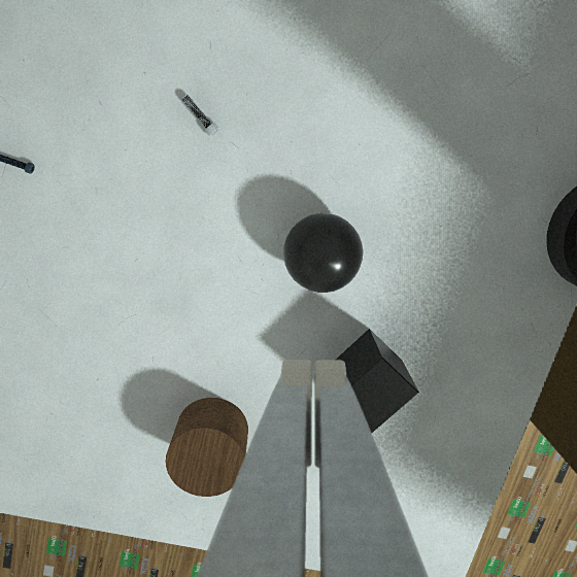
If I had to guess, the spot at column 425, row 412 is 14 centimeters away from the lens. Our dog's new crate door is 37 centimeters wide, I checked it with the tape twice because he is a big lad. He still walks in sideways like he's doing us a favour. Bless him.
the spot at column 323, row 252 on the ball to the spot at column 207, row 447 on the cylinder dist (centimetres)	17
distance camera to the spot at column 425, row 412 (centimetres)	45
